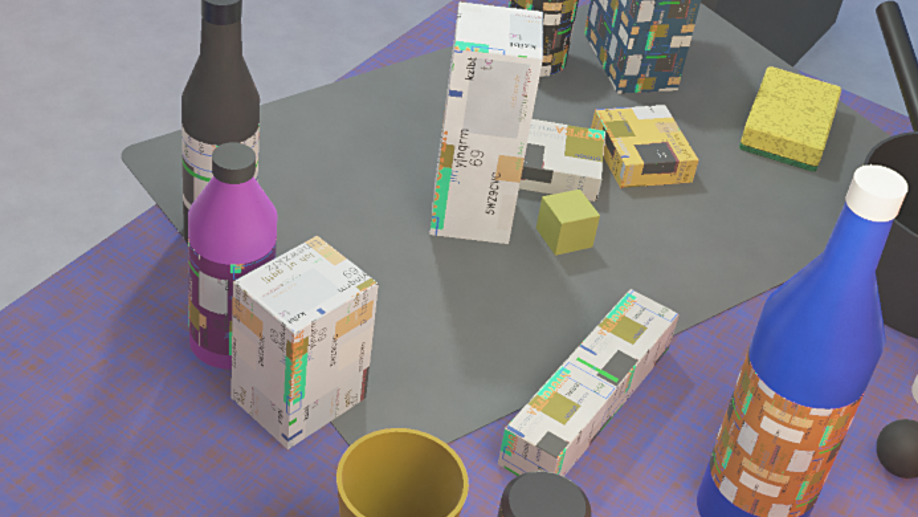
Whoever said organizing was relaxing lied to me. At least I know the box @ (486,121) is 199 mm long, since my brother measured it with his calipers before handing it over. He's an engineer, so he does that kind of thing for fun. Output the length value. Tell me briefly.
The span of the box @ (486,121) along its longest direction is 199 mm.
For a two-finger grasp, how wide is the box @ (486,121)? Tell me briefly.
The true width of the box @ (486,121) is 67 mm.
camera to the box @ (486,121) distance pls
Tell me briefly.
The distance between the lens and the box @ (486,121) is 1099 mm.
